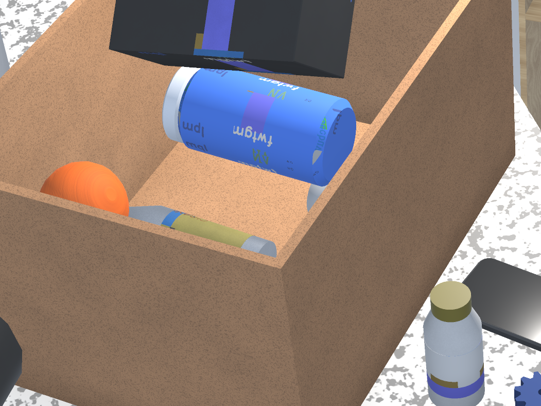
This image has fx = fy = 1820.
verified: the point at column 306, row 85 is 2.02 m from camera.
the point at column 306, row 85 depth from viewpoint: 2.02 m
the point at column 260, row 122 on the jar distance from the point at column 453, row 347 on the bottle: 0.31 m
